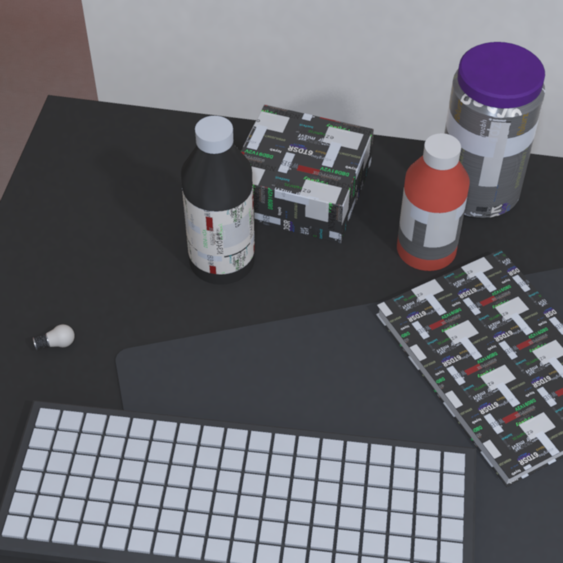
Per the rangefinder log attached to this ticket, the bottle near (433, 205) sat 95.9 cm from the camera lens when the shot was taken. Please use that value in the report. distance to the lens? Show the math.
Distance from the camera: about 95.9 cm (as stated)
So the depth is 95.9 cm.
